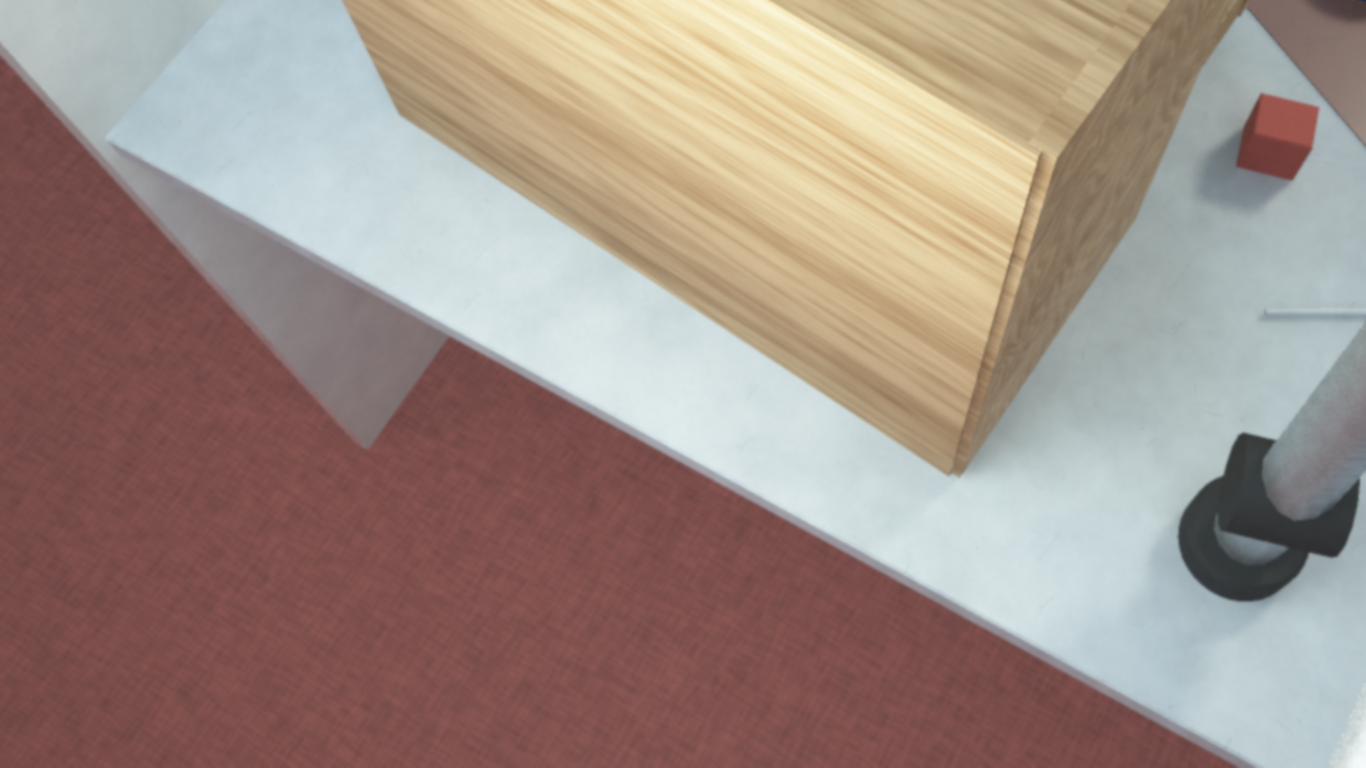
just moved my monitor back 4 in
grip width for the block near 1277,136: 2 in.
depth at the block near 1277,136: 41 in.
